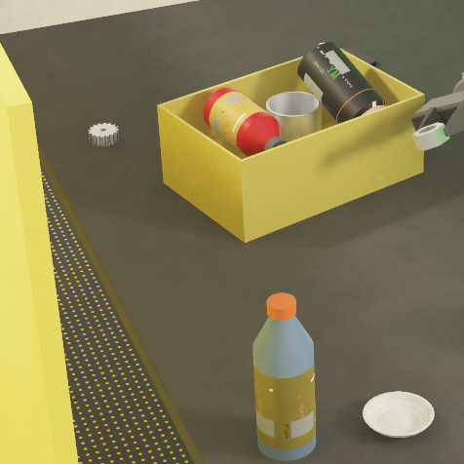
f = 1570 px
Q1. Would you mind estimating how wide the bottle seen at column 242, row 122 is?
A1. About 0.06 m.

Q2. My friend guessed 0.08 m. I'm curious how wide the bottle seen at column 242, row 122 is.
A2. About 0.06 m.

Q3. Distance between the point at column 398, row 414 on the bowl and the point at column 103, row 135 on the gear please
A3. About 0.75 m.

